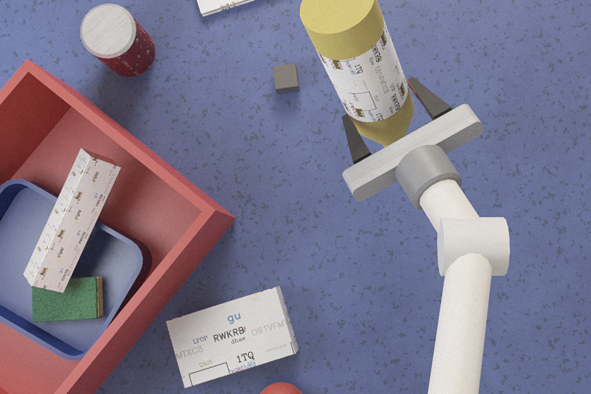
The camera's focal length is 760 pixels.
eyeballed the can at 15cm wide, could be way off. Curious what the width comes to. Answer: 7.1cm
